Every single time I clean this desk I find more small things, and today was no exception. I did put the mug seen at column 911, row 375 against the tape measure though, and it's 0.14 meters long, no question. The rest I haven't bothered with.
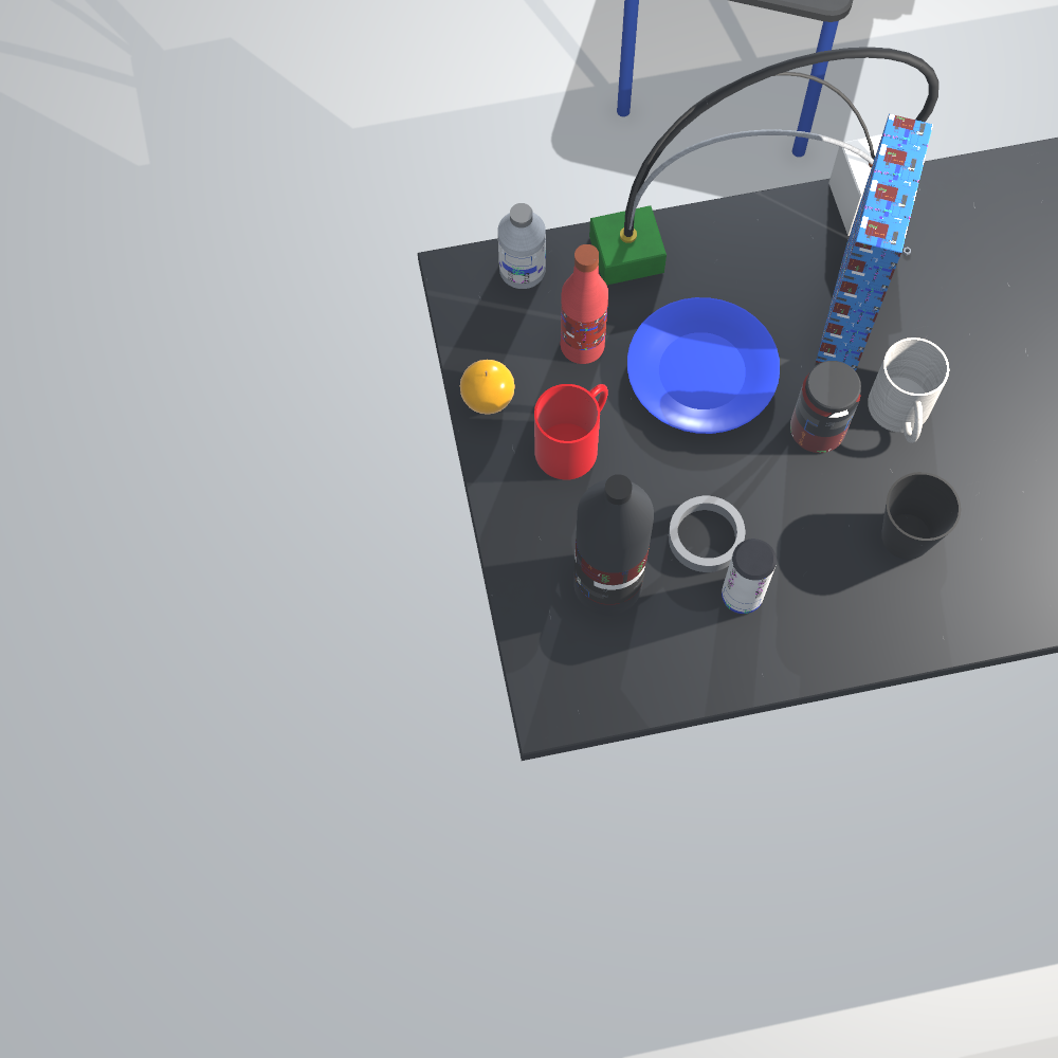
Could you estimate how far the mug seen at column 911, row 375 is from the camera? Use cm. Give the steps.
Physical size = 14.0 cm (your figure)
Edge pixels: (886, 428), (929, 341)
Size in the image = √((929 − 886)² + (428 − 341)²) = 97 px
Focal length ≈ 1640 px
Distance from the camera = focal length × physical size ÷ size in the image = 1640 × 14.0 ÷ 97 = 236.7 cm
